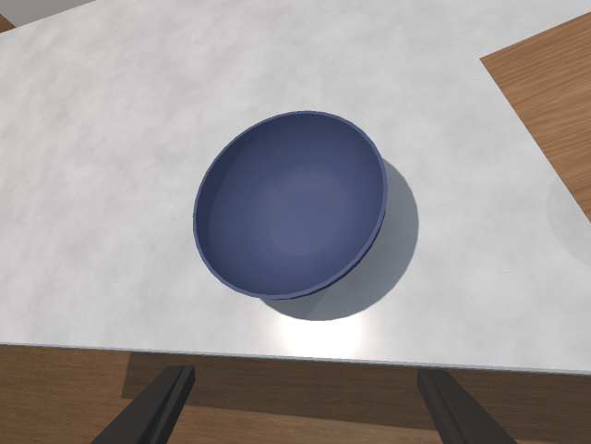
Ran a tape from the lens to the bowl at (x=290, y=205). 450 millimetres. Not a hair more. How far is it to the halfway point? 225 millimetres
